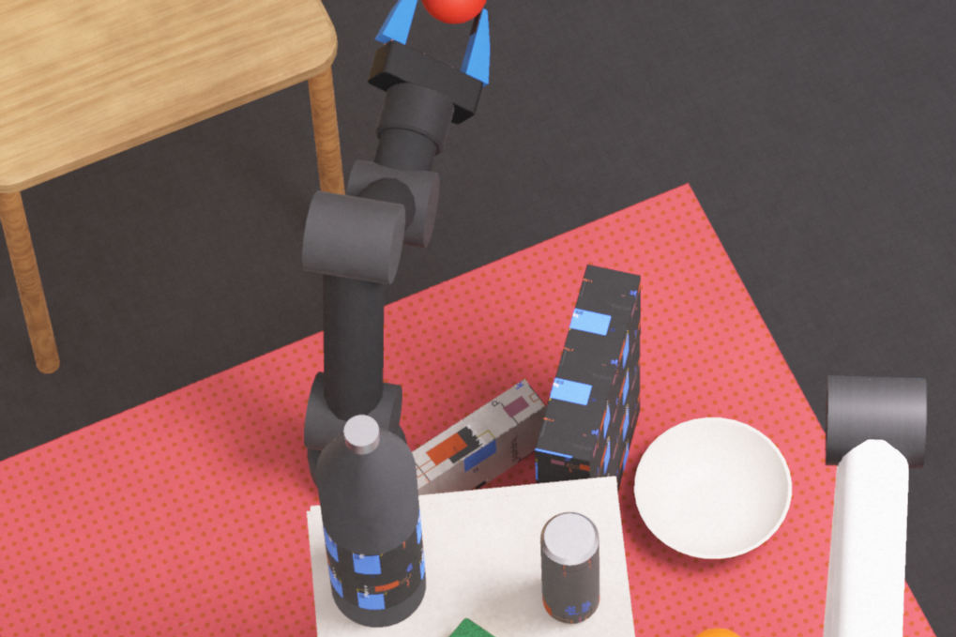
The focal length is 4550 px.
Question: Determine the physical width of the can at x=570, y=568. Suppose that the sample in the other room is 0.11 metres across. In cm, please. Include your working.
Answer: Depth ≈ 407.8 cm
Edge pixels: (541, 568), (599, 567)
Apparent size = √((599 − 541)² + (568 − 567)²) = 58 px
Physical size = depth × apparent size ÷ focal length = 407.8 × 58 ÷ 4550 = 5.2 cm
